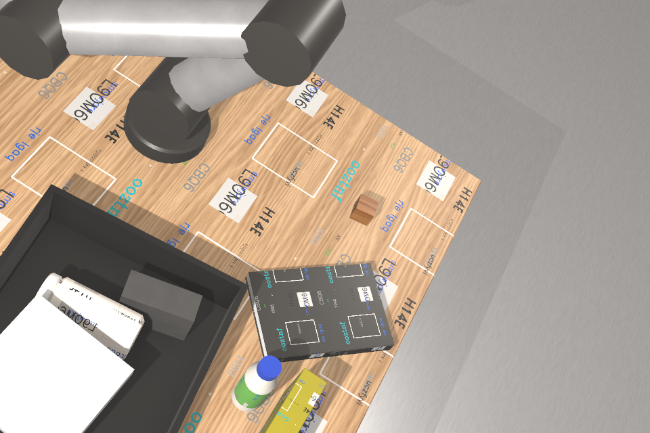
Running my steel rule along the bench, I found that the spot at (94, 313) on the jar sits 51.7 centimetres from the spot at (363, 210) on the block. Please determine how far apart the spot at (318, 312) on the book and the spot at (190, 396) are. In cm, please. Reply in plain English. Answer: As the crow flies, the spot at (318, 312) on the book to the spot at (190, 396) is 28.8 centimetres.
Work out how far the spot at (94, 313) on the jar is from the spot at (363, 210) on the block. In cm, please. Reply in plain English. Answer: The Euclidean distance from the spot at (94, 313) on the jar to the spot at (363, 210) on the block measures 51.7 centimetres.
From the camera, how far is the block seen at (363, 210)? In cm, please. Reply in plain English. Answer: The z-distance from the camera to the block seen at (363, 210) is 163.9 centimetres.
